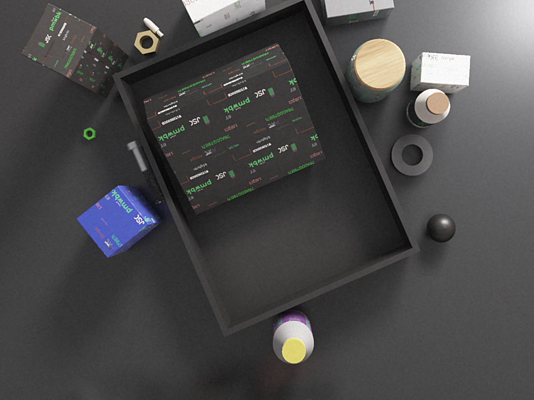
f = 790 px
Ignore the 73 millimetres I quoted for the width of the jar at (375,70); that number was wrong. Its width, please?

Roughly 72 millimetres.

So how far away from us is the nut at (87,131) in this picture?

Roughly 1175 millimetres.

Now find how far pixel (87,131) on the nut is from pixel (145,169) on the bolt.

Roughly 107 millimetres.

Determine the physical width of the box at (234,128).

Roughly 200 millimetres.

